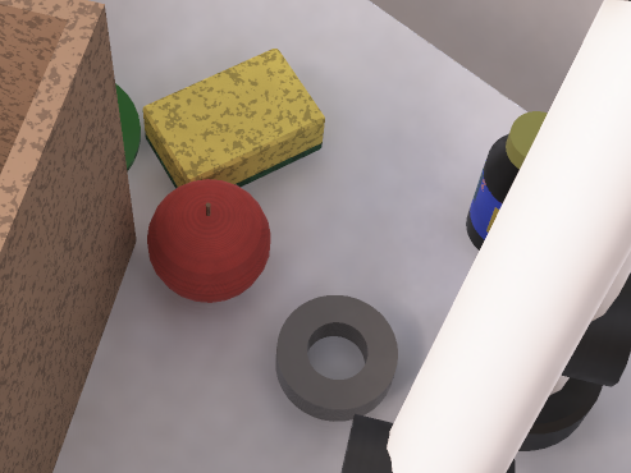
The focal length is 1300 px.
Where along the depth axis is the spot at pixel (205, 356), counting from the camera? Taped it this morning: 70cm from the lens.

70cm

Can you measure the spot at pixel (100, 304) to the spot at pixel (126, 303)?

3.5cm

